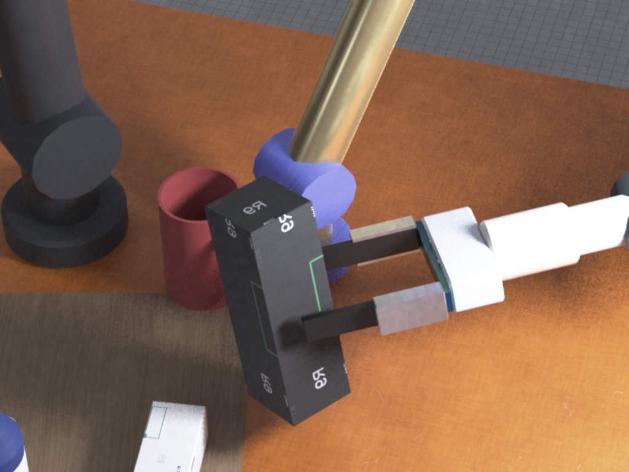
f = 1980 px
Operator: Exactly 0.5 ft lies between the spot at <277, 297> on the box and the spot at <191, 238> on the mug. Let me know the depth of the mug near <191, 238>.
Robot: 4.6 ft
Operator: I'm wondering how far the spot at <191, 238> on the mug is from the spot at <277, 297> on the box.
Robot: 0.5 ft
